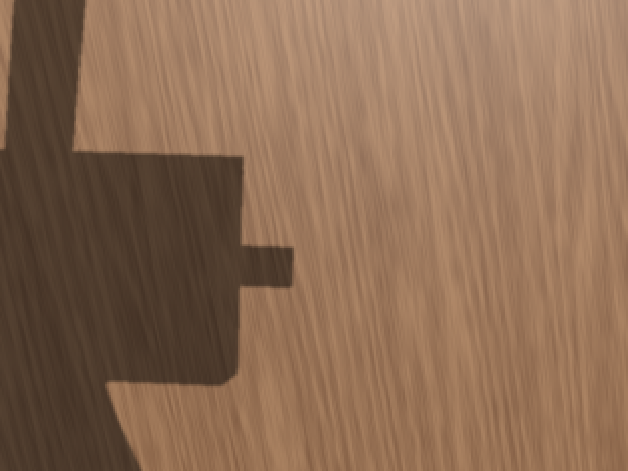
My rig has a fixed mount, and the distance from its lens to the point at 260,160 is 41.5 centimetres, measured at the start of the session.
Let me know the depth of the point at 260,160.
41.5 centimetres
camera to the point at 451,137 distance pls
About 41.3 centimetres
